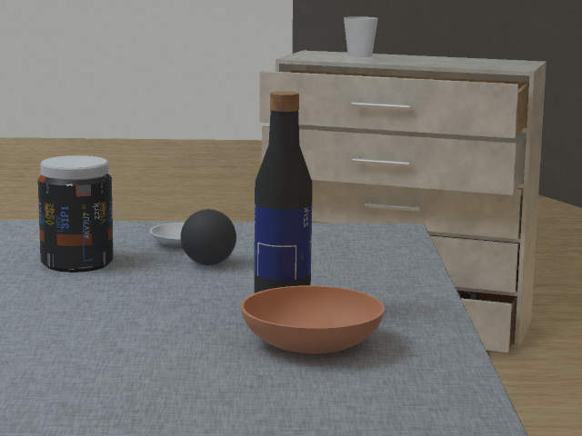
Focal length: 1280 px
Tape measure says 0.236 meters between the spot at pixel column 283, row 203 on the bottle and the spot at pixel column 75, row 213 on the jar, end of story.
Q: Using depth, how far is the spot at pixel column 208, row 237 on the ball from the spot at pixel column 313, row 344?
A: 0.278 meters
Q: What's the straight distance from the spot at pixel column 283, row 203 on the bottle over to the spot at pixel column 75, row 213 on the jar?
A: 0.236 meters
